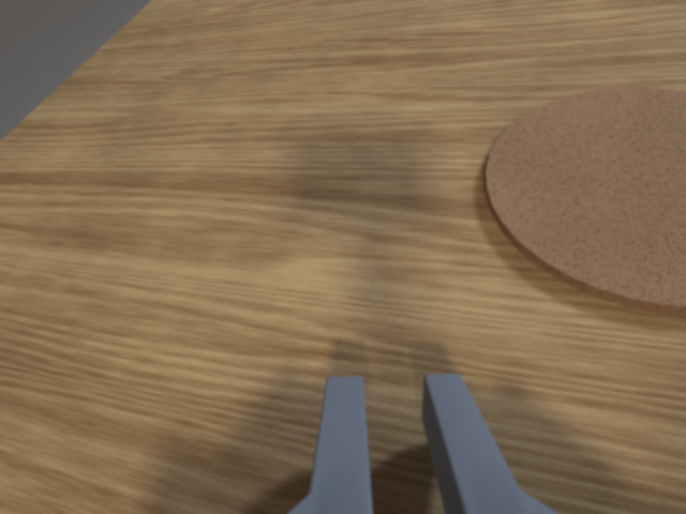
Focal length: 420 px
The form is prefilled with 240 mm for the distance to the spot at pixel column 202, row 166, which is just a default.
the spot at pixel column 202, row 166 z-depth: 184 mm
